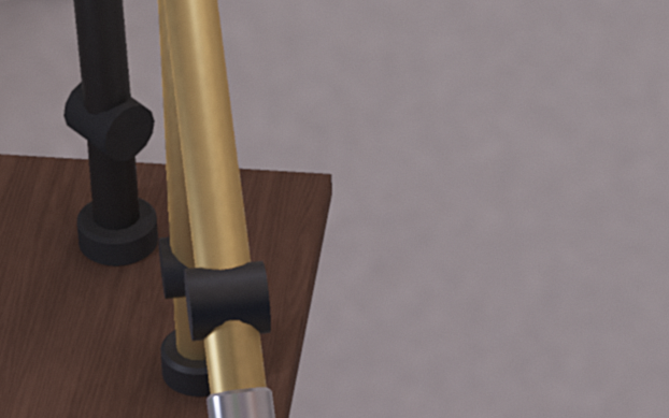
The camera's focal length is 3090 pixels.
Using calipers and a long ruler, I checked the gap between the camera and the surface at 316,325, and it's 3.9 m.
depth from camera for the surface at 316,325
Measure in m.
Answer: 3.9 m
